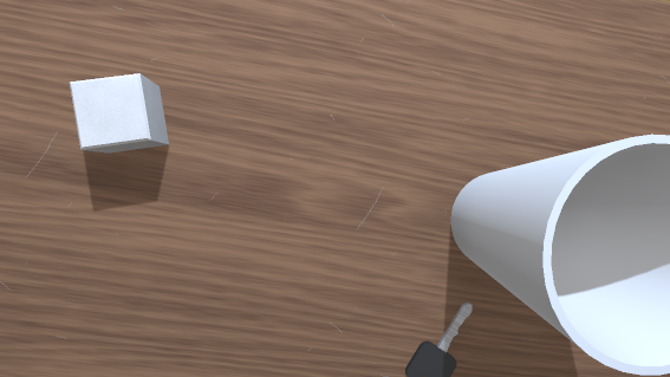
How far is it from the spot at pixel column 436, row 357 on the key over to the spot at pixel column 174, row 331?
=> about 15.3 centimetres
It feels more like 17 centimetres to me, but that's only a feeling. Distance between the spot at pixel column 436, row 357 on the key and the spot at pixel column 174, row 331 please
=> about 15.3 centimetres
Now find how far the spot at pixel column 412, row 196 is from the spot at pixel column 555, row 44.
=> about 13 centimetres
